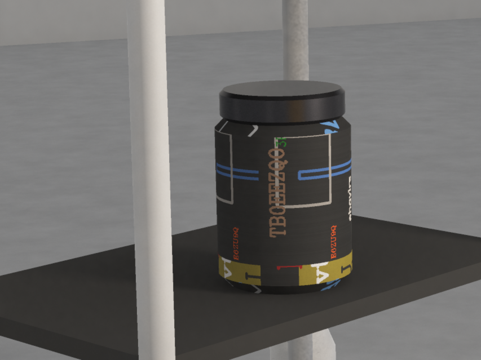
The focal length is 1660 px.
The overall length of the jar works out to 115 mm.
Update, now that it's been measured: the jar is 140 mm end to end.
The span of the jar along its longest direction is 140 mm.
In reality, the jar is 85 mm wide.
